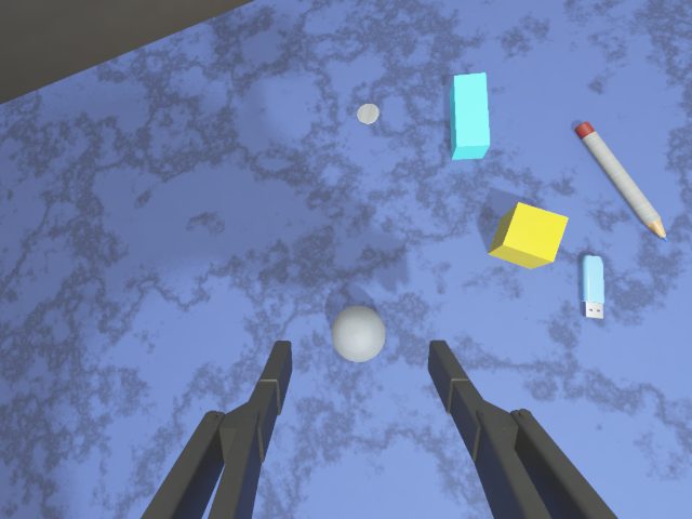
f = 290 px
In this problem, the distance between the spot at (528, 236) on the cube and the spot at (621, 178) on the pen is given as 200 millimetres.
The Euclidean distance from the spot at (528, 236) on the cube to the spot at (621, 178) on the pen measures 200 millimetres.
